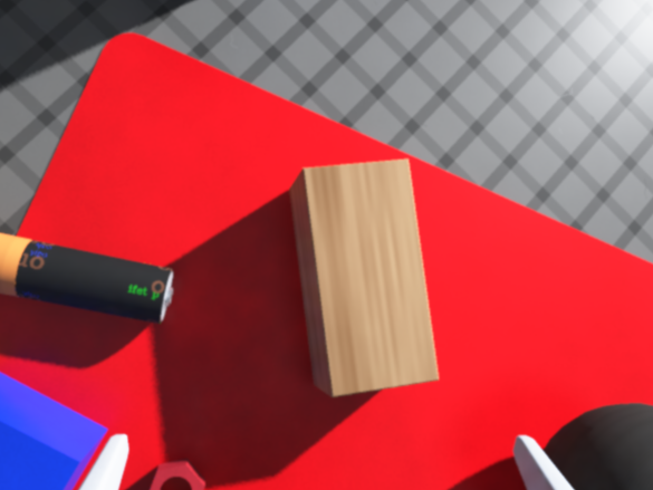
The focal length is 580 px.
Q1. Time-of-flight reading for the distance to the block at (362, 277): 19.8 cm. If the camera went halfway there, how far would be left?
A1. 9.9 cm

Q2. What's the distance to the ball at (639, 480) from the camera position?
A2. 18 cm

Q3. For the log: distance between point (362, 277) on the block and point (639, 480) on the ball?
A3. 10.7 cm

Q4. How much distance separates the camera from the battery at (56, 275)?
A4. 19.1 cm

